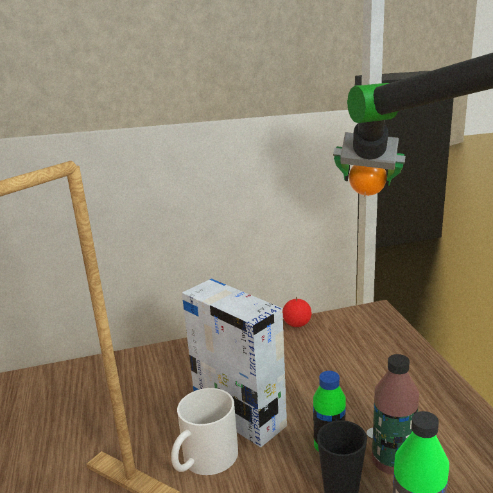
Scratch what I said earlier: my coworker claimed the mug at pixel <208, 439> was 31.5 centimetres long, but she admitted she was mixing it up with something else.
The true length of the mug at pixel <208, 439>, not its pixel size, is 12.5 centimetres.
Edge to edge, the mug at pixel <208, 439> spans 8.5 centimetres.
